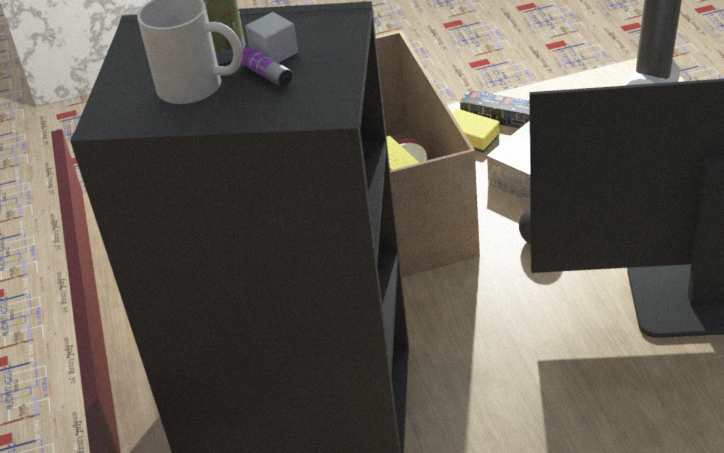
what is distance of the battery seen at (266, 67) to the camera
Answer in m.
~1.3 meters
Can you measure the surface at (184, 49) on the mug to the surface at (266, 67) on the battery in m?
~0.1 meters
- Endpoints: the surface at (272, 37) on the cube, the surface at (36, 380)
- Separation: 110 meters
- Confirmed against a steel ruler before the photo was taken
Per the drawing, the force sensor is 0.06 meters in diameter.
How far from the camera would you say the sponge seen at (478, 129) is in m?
~2.16 meters
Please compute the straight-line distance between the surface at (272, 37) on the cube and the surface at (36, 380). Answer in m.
Roughly 1.75 meters. The 110 meters figure must have the wrong number or unit.
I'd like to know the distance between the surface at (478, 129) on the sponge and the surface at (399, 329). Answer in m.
~0.54 meters
